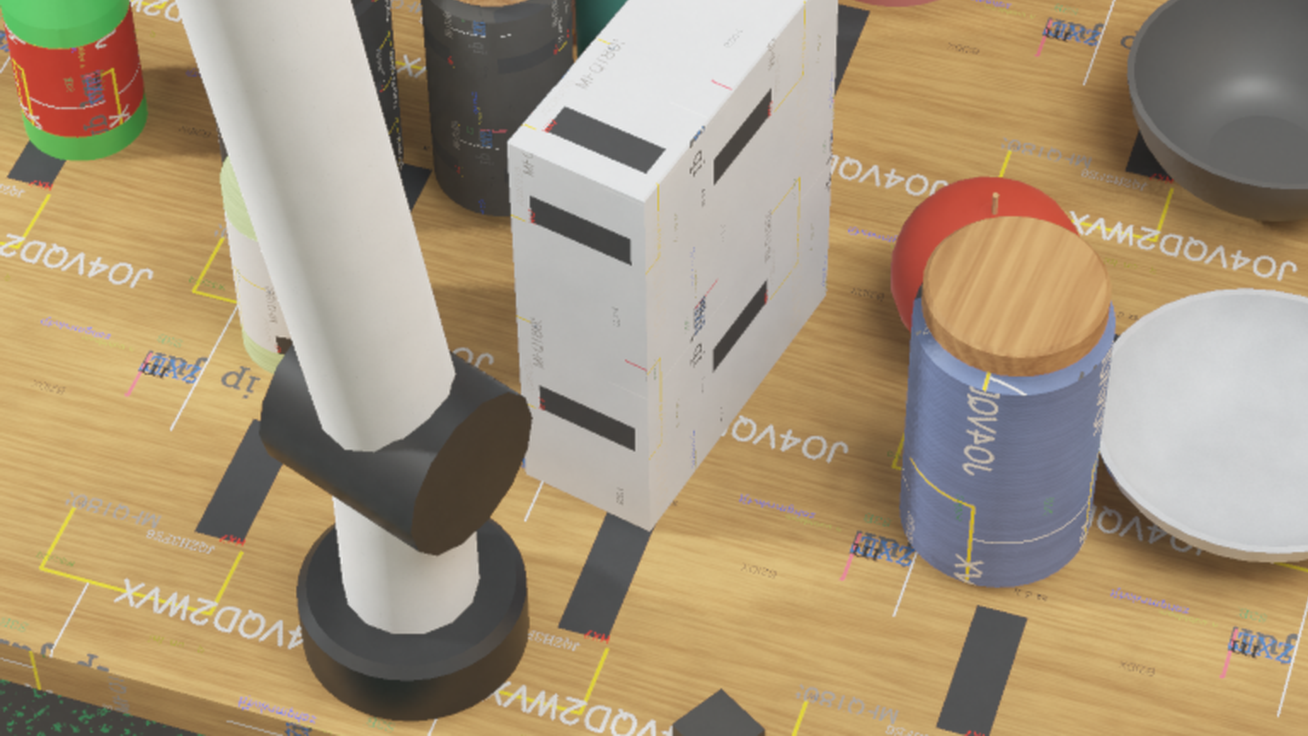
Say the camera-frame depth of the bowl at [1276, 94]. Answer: 1.63 meters
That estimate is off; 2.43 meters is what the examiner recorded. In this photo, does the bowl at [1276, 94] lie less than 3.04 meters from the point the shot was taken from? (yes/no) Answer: yes
